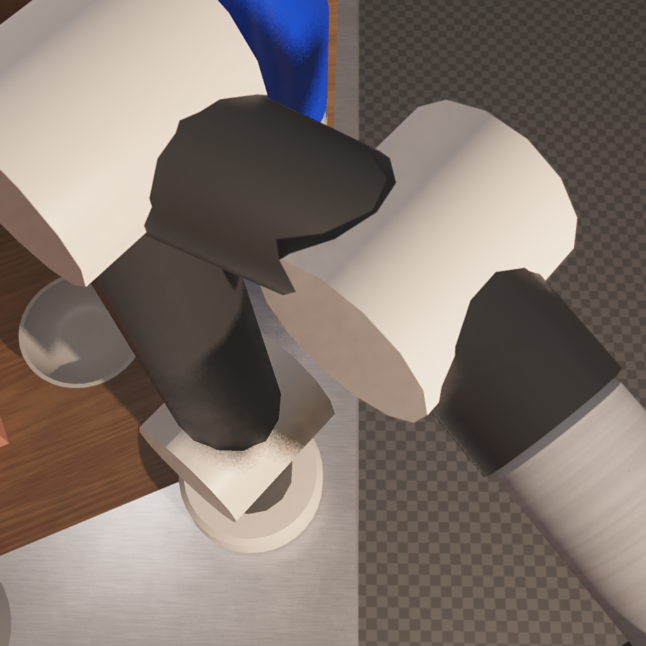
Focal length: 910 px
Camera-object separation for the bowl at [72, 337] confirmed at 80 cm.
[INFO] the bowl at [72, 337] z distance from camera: 80 cm
